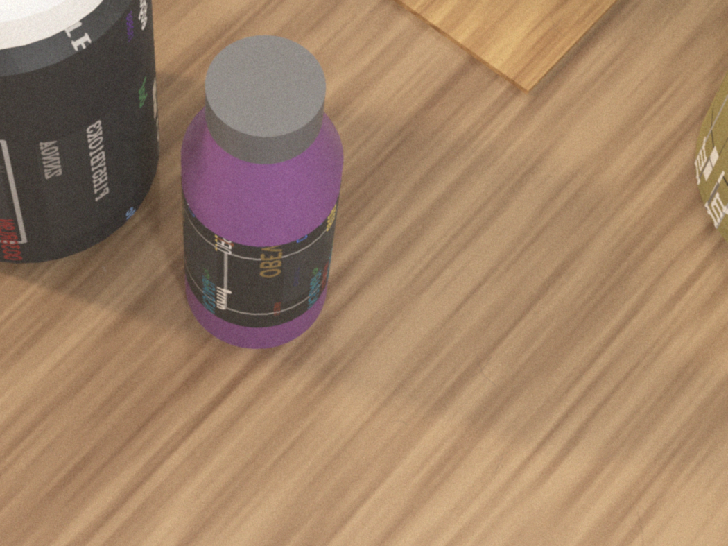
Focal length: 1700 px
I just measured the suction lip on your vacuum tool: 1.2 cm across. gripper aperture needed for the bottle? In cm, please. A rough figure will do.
4 cm
